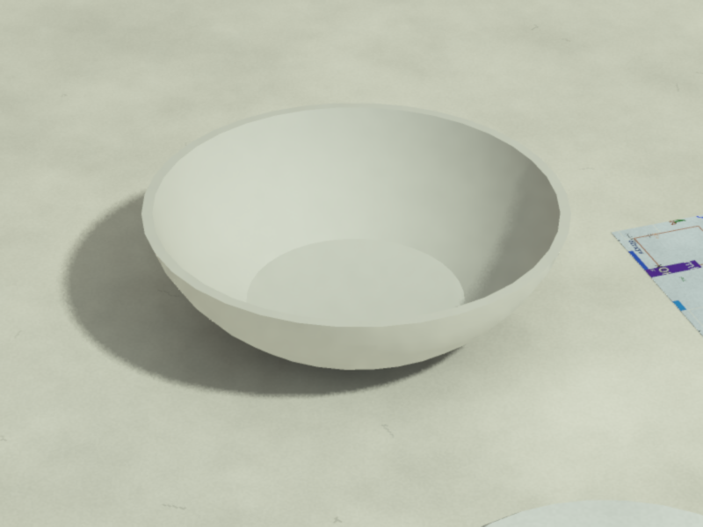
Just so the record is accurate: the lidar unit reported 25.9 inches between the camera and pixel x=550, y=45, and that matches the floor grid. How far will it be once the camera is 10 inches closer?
That would be 15.9 inches.
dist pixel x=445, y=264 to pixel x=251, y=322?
It comes to 3.6 inches.
